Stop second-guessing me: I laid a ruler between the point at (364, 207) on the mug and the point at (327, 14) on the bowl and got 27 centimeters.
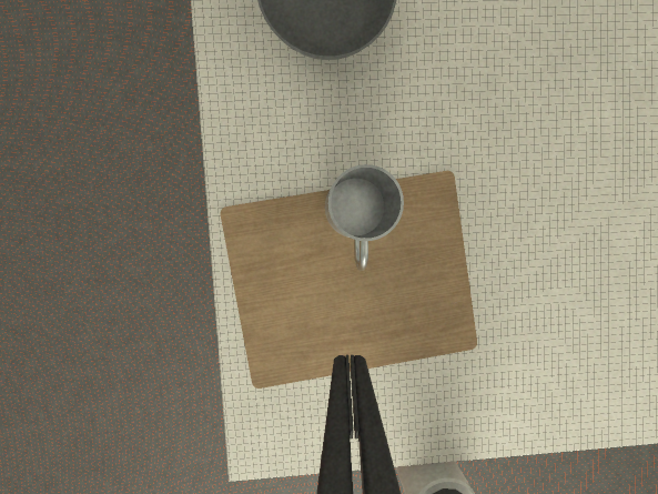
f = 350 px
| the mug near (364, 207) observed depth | 50.8 centimeters |
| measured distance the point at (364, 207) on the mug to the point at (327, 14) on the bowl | 27 centimeters |
